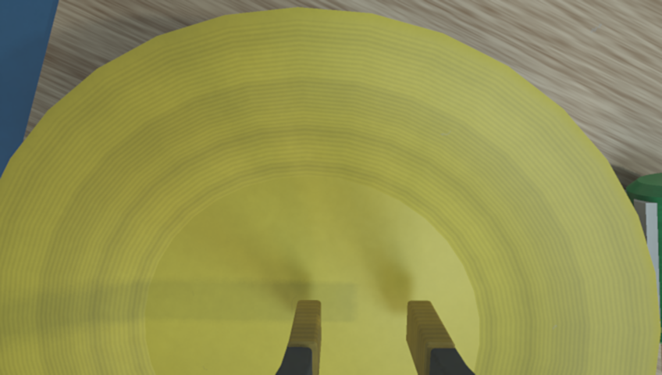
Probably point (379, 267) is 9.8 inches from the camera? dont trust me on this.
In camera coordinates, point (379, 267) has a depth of 4.9 inches.
